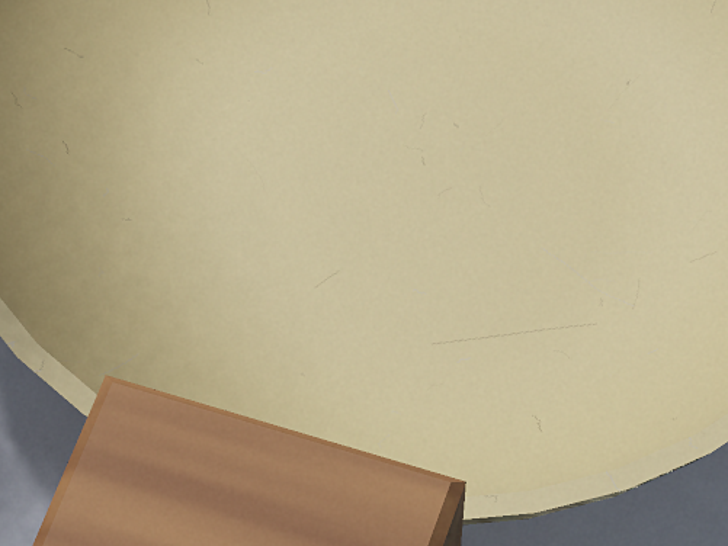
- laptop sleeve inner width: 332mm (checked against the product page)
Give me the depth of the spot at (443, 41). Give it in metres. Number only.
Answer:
0.51
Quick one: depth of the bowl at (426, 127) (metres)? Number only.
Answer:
0.503
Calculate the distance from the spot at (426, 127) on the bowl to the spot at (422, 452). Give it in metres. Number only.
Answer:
0.052
